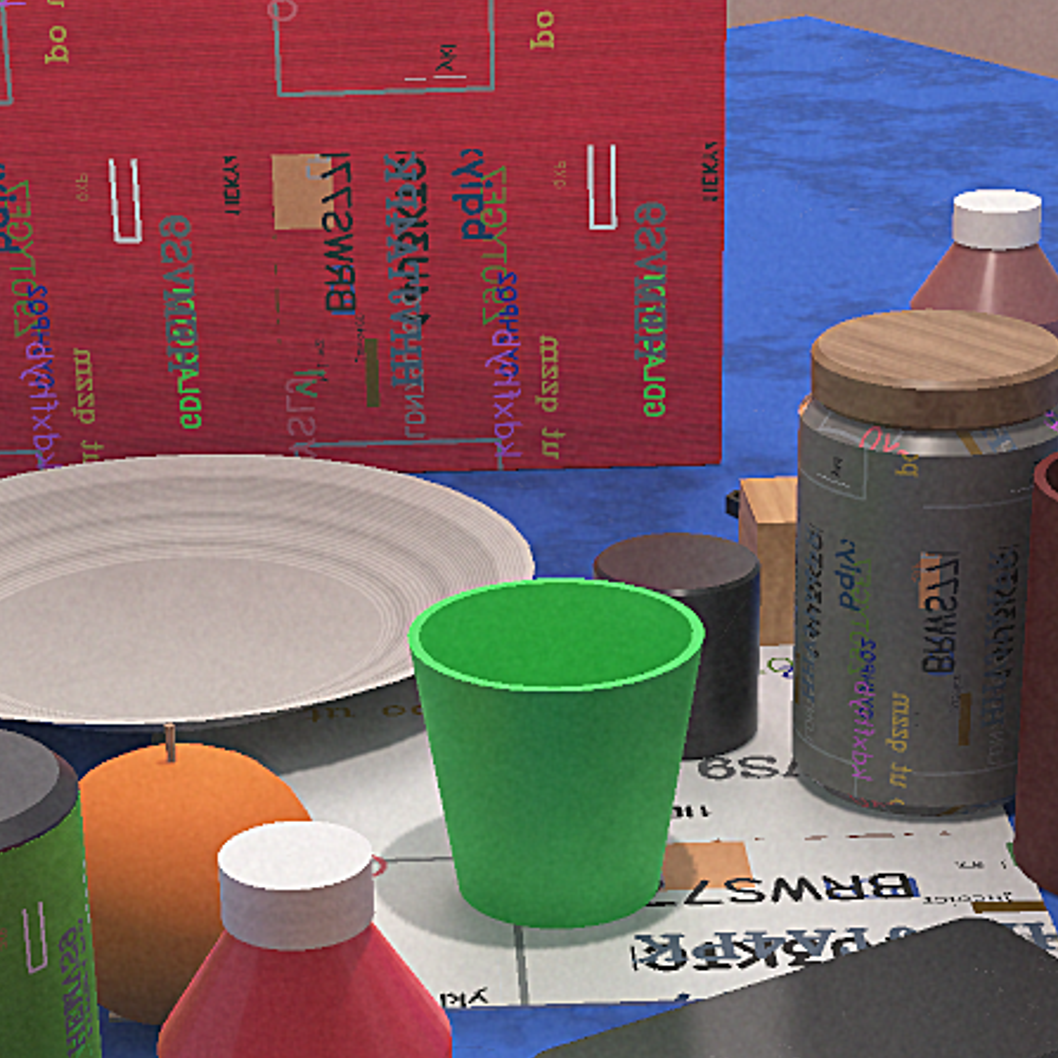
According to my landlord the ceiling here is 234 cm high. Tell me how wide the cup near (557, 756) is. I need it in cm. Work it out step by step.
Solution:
Depth ≈ 84.0 cm
Opposite edges: (435, 776), (688, 726)
Span in the image = √((688 - 435)² + (776 - 726)²) = 258 px
Focal length ≈ 3110 px
Real span = depth · span in the image / focal length = 84.0 · 258 / 3110 = 7.0 cm
